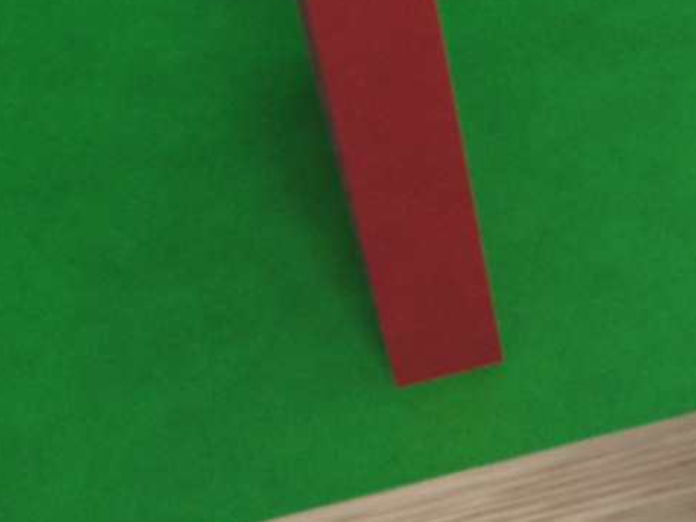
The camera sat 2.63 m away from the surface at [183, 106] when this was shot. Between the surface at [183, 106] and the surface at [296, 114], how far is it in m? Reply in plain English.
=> The segment joining the surface at [296, 114] and the surface at [183, 106] has a length of 0.13 m.
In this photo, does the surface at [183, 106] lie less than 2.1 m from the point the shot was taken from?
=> no
